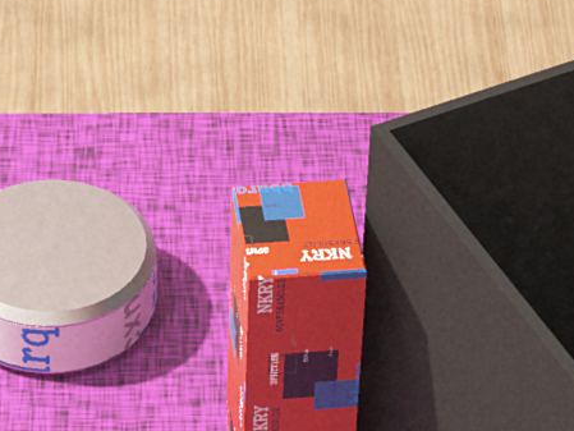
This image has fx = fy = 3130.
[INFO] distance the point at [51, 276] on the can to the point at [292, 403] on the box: 200 millimetres
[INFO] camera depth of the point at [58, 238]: 1268 millimetres
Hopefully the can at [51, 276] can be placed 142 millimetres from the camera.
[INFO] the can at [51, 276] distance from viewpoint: 1252 millimetres
